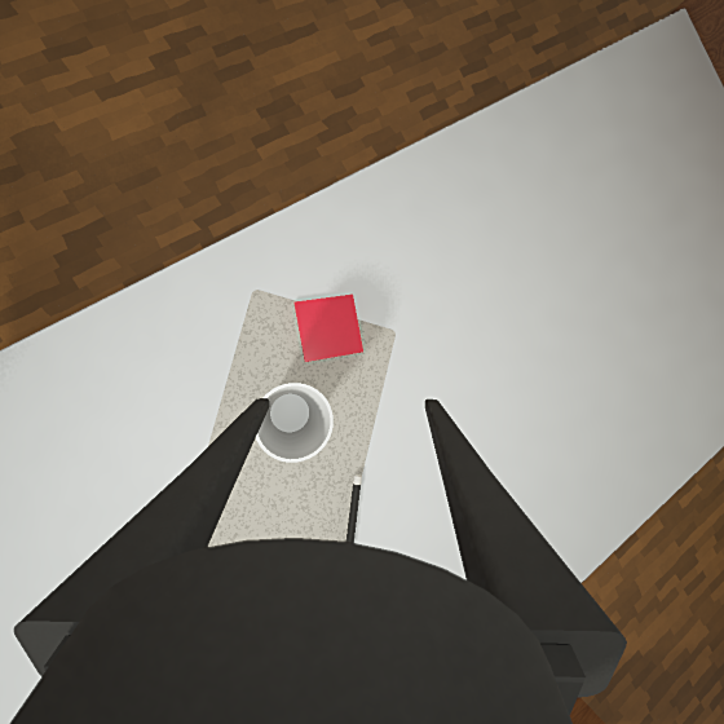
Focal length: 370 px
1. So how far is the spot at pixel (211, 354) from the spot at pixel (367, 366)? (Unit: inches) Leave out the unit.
8
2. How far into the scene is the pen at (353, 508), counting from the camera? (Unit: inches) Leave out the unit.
18.9
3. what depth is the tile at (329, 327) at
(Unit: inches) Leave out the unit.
19.3
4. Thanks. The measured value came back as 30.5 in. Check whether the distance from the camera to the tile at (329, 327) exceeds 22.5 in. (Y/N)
Y
